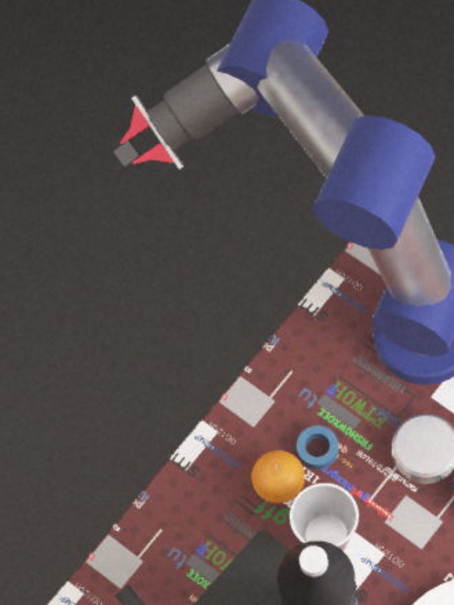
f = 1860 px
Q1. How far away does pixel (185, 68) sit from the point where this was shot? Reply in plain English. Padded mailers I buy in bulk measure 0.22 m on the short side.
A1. The camera depth at pixel (185, 68) is 3.53 m.

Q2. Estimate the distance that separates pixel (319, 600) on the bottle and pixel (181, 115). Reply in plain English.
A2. The straight-line distance between pixel (319, 600) on the bottle and pixel (181, 115) is 0.62 m.

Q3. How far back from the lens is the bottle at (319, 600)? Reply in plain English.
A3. Along the camera's viewing axis, the bottle at (319, 600) is 2.05 m out.

